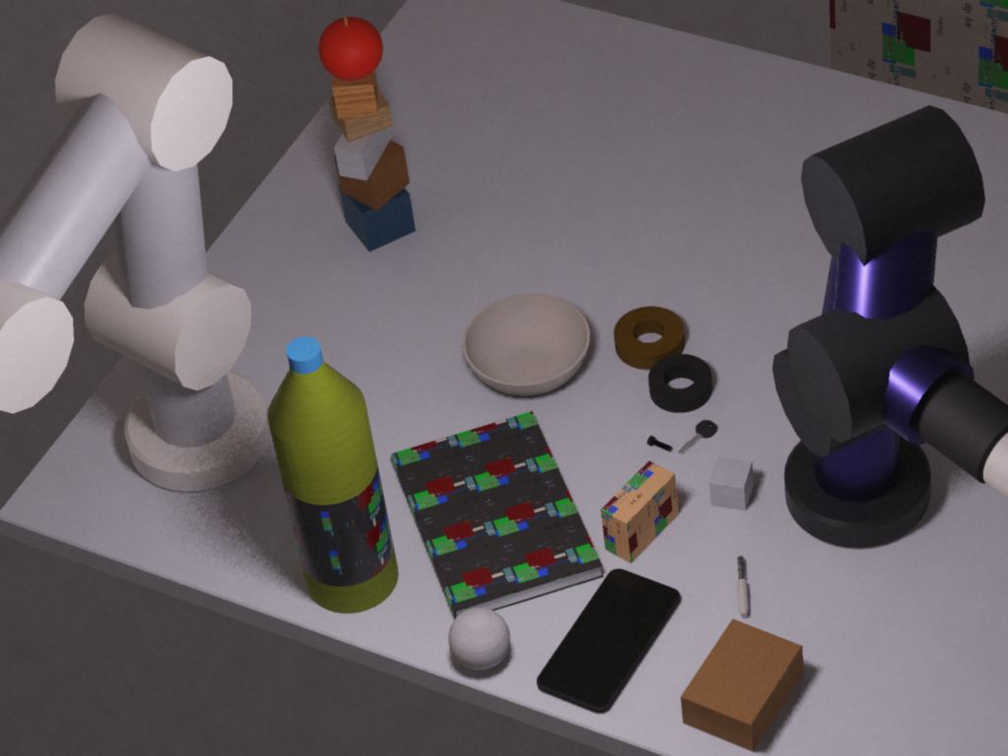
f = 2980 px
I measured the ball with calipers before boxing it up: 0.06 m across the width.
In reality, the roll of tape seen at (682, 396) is 0.07 m wide.
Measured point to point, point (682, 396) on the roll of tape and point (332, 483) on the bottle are 0.45 m apart.
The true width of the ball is 0.06 m.
